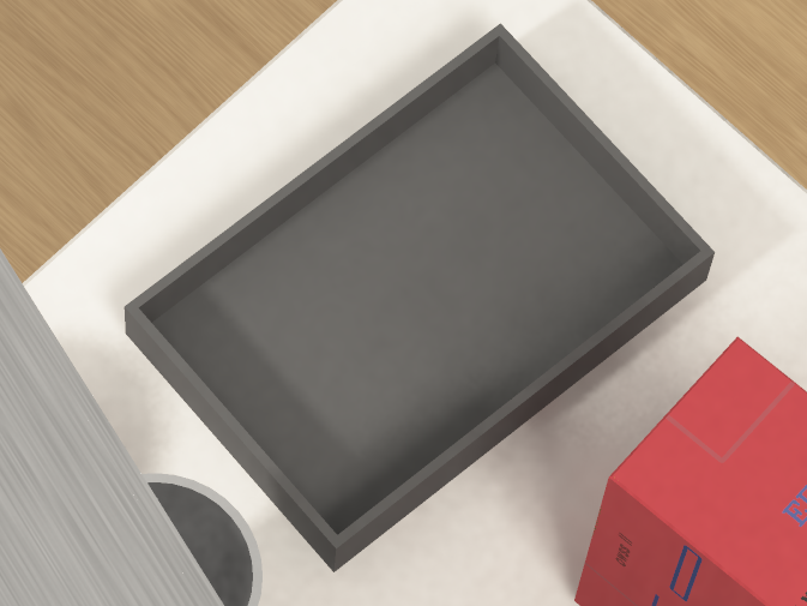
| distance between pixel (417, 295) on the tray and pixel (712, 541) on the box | 0.19 m |
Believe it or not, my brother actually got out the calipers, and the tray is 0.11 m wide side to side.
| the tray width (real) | 0.11 m |
